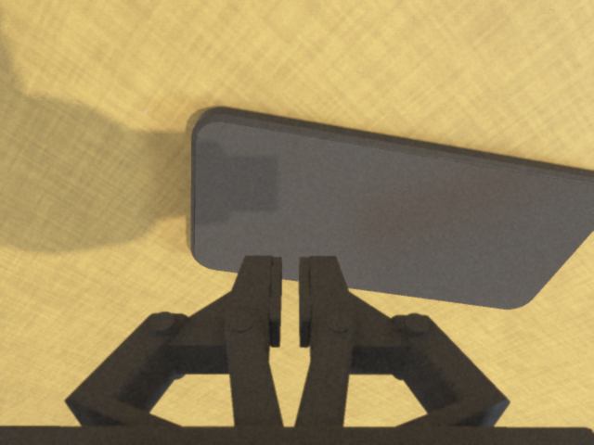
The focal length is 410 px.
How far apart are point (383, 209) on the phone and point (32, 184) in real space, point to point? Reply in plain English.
From point (383, 209) on the phone to point (32, 184) it is 13.8 centimeters.
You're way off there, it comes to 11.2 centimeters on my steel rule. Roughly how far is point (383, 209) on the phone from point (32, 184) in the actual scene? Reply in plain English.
In the real scene, point (383, 209) on the phone and point (32, 184) are separated by 11.2 centimeters, point to point.
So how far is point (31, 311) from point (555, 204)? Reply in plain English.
The Euclidean distance from point (31, 311) to point (555, 204) measures 20.4 centimeters.
